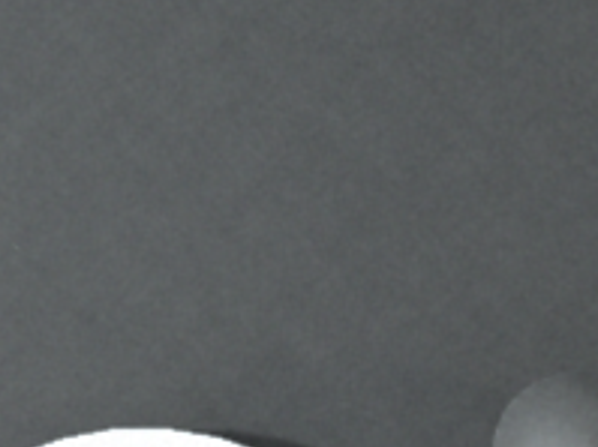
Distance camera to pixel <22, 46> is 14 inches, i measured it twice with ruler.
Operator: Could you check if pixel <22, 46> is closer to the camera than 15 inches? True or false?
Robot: true
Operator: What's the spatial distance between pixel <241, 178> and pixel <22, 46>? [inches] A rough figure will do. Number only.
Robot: 3
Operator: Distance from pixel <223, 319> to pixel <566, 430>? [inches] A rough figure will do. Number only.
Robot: 4
